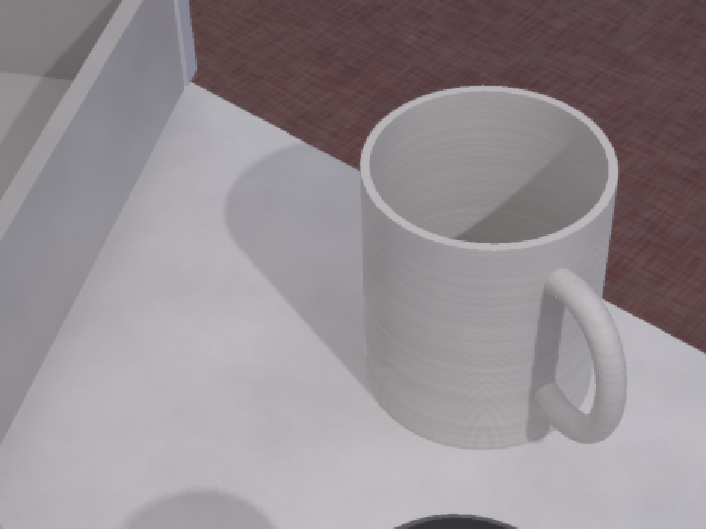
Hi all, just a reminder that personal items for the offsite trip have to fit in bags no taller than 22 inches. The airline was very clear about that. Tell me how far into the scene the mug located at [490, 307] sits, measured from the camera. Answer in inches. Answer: 18 inches.
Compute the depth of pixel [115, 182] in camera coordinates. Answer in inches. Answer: 23 inches.
